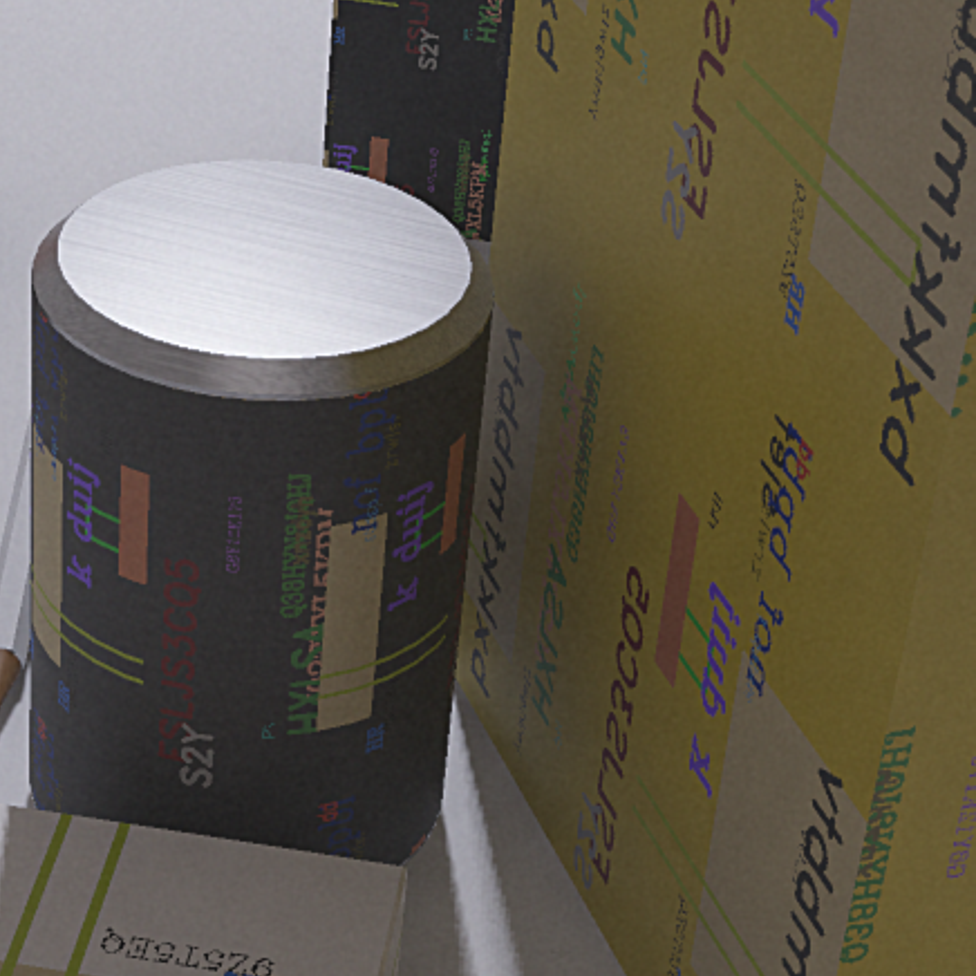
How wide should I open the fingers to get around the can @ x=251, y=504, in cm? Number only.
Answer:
7.1
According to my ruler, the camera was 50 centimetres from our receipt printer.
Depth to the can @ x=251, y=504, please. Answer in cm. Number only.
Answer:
45.3
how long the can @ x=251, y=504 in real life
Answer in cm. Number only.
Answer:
11.3
